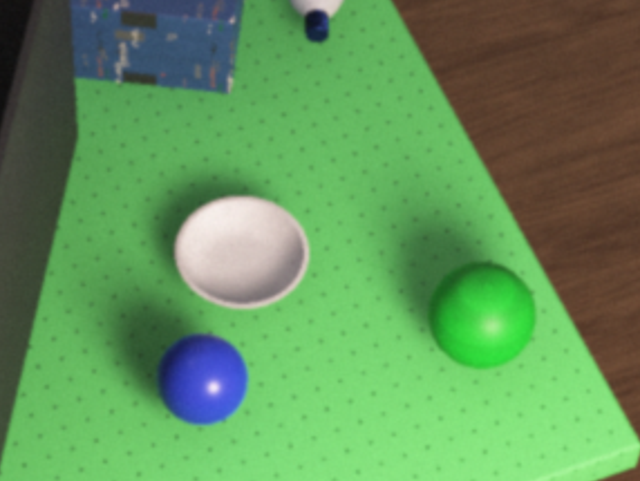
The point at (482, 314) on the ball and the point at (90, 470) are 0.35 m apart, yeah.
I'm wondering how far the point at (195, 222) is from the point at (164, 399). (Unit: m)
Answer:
~0.19 m.
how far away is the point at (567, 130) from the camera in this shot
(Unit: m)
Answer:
~3.47 m.
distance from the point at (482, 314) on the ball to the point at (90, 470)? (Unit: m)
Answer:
0.35 m.
